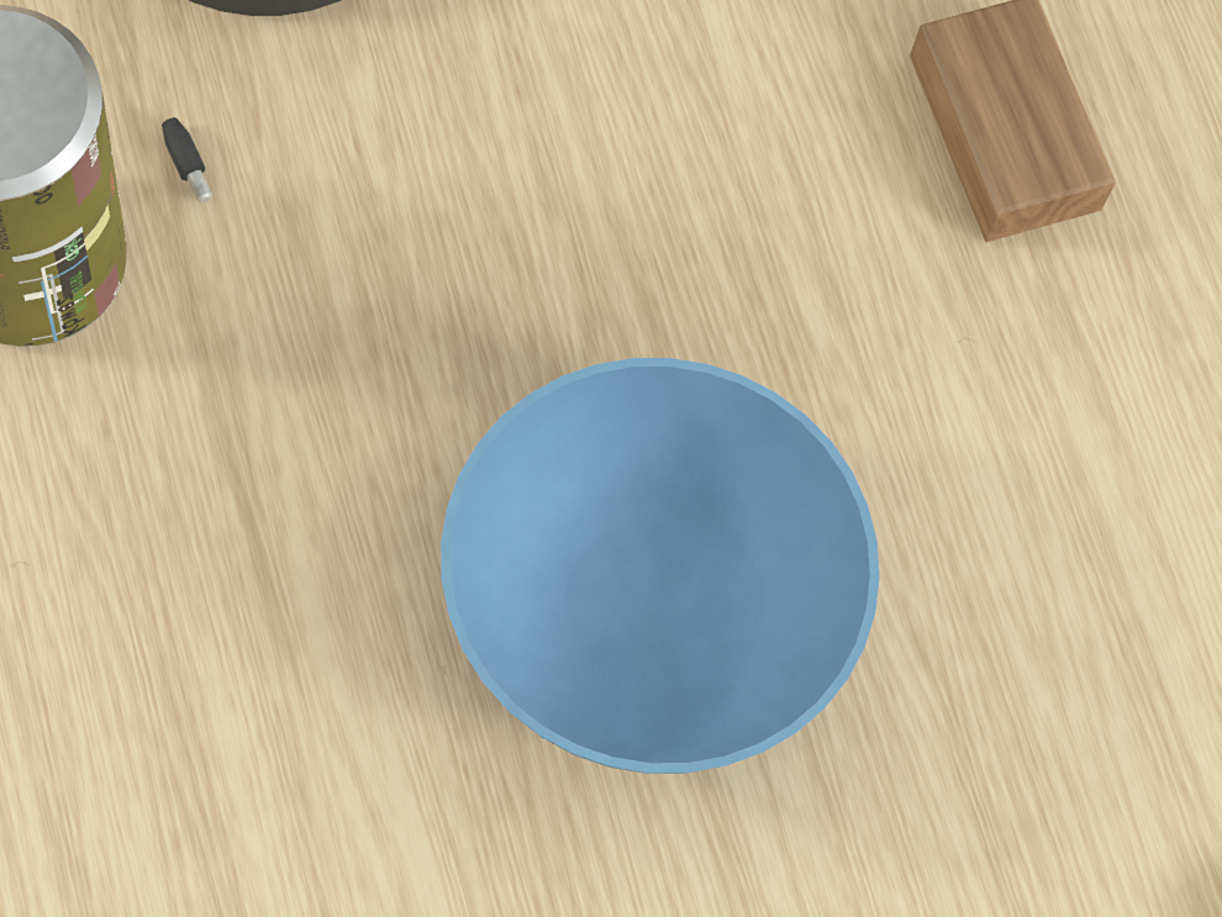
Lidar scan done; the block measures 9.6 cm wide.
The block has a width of 9.6 cm.
